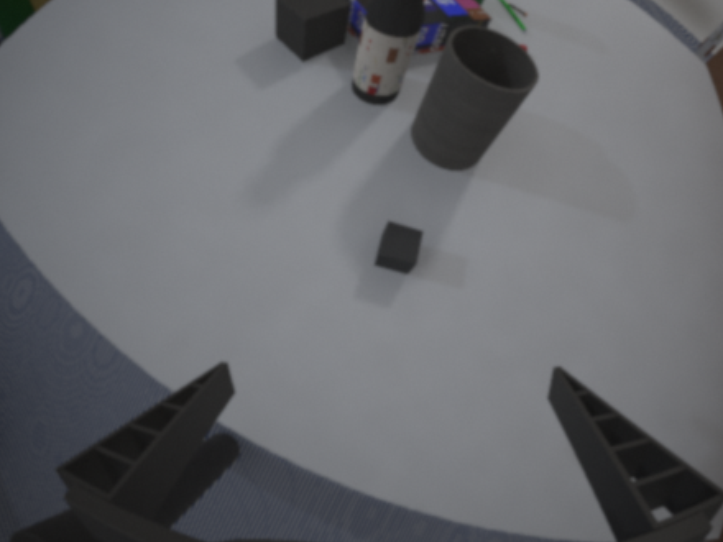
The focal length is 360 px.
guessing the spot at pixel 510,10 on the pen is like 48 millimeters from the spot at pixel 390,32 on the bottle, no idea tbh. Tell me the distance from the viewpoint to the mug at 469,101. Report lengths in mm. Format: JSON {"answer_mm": 237}
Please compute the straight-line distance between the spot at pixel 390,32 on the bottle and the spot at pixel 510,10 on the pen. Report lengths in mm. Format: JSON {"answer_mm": 342}
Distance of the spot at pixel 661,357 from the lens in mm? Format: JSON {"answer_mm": 297}
